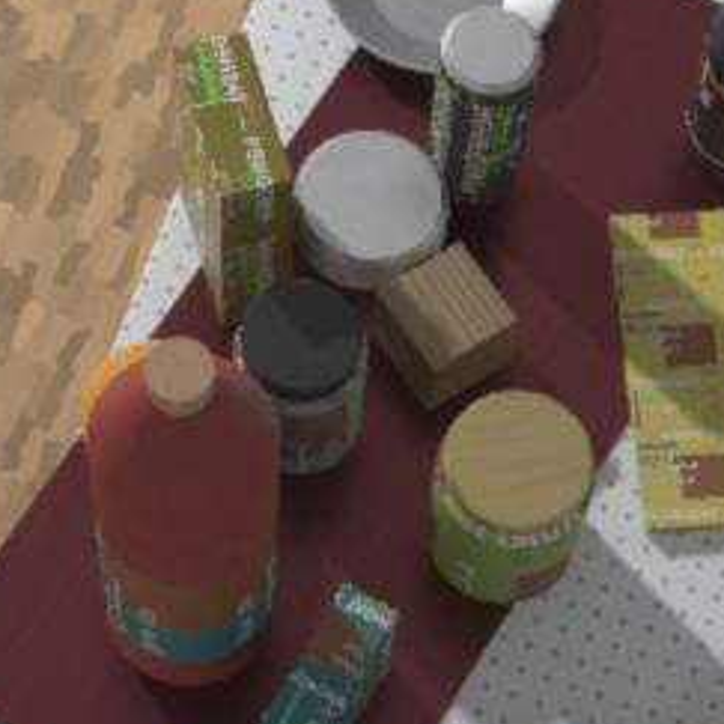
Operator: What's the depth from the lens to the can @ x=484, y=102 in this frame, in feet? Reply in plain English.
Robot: The camera is 5.1ft from the can @ x=484, y=102.
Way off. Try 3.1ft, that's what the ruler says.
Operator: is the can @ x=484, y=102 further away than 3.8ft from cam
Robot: No.
